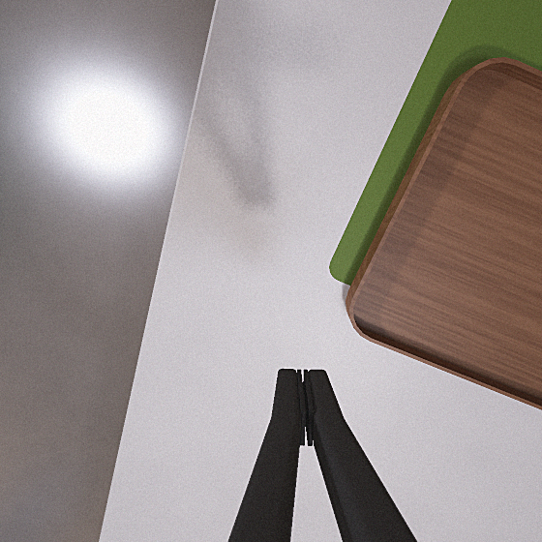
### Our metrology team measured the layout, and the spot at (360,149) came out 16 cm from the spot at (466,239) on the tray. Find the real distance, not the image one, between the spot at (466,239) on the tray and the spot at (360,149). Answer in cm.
It comes to 16 cm.

